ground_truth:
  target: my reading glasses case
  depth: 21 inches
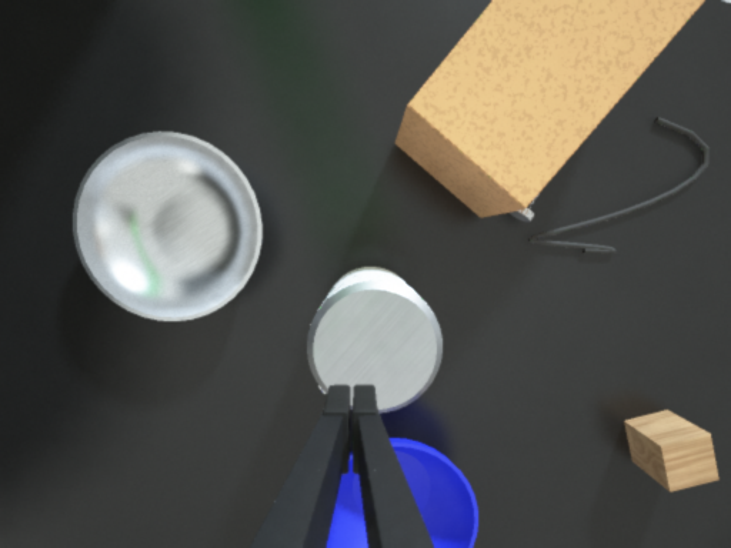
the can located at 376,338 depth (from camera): 7 inches
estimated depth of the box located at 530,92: 8 inches
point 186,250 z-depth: 11 inches
